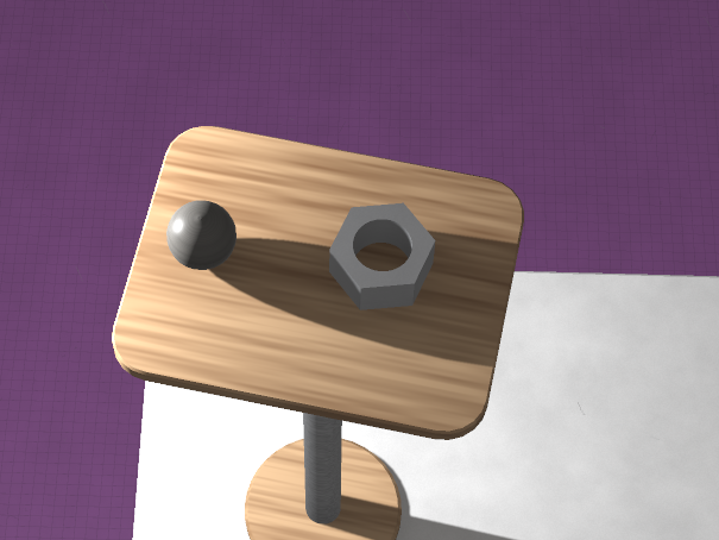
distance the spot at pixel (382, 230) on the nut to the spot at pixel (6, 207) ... 1285 mm
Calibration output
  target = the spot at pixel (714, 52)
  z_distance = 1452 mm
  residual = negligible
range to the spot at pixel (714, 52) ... 1452 mm
